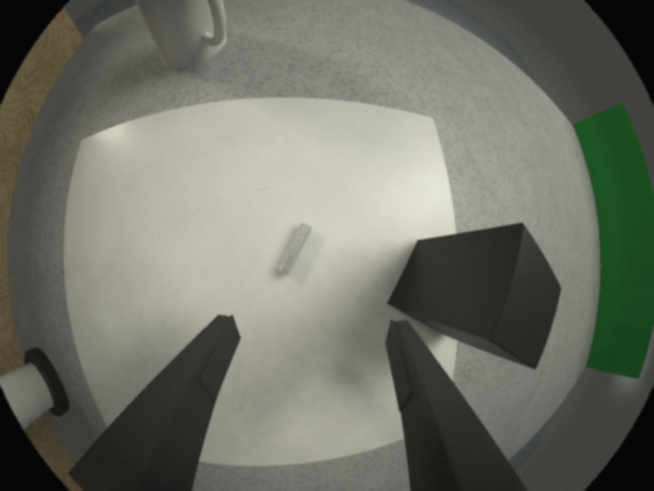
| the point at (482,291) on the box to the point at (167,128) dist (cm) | 23.7 |
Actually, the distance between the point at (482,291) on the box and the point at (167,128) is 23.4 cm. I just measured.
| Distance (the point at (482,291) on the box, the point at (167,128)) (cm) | 23.4 |
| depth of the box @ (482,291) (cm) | 7.9 |
